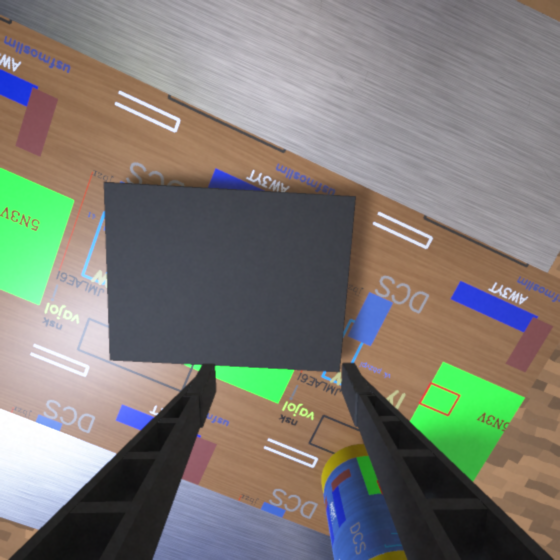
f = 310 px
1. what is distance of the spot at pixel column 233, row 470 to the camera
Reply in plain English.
The z-distance from the camera to the spot at pixel column 233, row 470 is 10.8 inches.
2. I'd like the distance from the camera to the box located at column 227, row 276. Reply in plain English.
The distance from the camera to the box located at column 227, row 276 is 8.8 inches.
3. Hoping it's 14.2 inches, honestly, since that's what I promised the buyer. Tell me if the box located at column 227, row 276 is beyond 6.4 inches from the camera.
Yes
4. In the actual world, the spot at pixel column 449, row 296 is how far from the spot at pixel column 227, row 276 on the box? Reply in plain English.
A straight line from the spot at pixel column 227, row 276 on the box to the spot at pixel column 449, row 296 would be 6.9 inches long.
